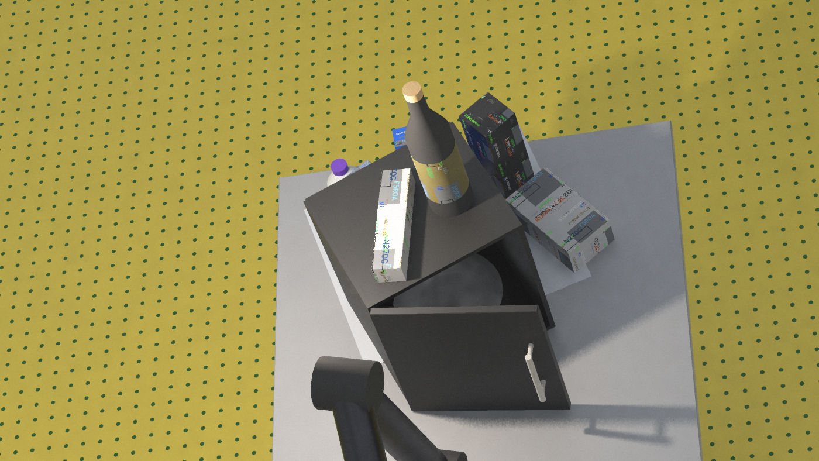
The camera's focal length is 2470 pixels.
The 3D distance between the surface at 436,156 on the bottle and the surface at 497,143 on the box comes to 41 cm.
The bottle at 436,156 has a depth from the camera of 397 cm.
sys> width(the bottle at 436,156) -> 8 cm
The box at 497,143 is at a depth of 469 cm.
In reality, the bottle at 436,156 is 8 cm wide.
